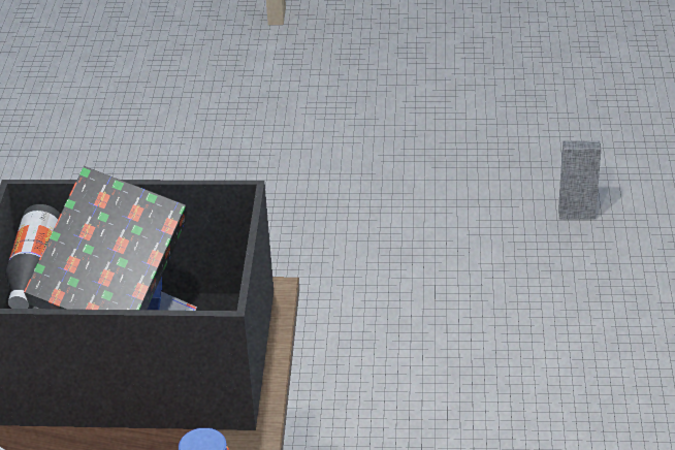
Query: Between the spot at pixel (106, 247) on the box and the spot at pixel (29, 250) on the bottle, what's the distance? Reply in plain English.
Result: I'd say 0.15 m.
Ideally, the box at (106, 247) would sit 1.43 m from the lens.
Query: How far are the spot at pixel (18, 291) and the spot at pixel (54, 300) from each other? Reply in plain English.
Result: Somewhere around 0.09 m.
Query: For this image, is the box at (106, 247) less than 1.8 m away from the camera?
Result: No.
